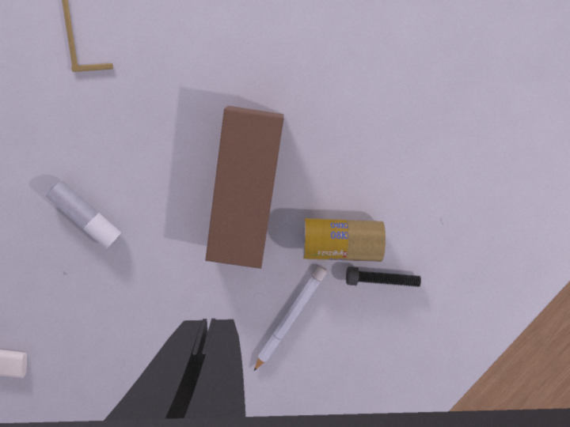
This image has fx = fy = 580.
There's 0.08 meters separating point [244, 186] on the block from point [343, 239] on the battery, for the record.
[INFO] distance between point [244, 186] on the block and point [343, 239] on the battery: 0.08 meters
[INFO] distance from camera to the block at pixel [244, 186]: 0.392 meters
